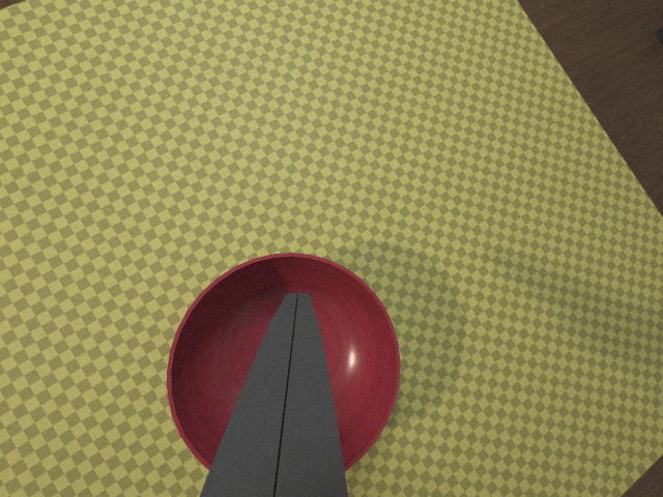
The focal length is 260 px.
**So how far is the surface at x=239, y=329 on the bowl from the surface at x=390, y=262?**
Close to 16.1 centimetres.

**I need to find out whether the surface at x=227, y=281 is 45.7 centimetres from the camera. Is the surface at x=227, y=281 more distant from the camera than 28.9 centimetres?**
No

